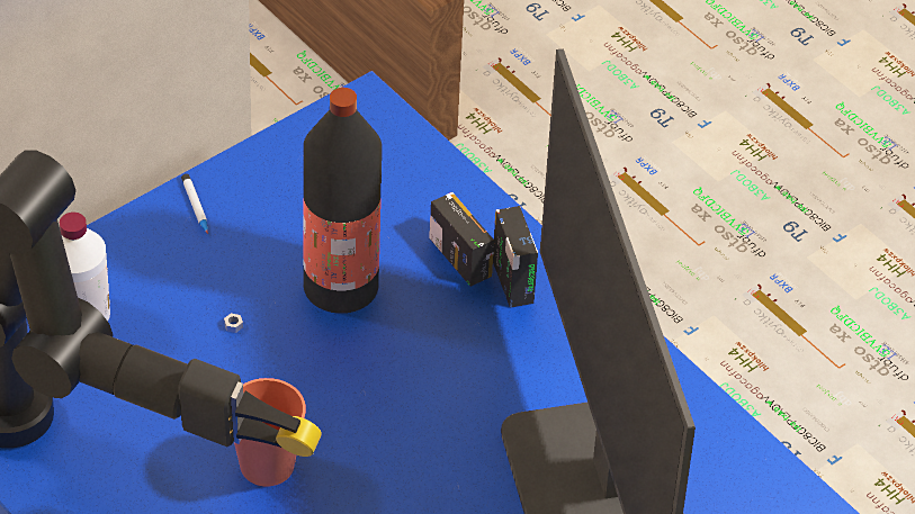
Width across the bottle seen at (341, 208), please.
The width of the bottle seen at (341, 208) is 0.3 feet.

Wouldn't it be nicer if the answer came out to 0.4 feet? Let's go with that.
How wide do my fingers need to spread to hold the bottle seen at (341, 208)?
Edge to edge, the bottle seen at (341, 208) spans 0.3 feet.

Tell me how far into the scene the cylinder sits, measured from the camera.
Seen from the camera, the cylinder lies at a depth of 10.4 feet.

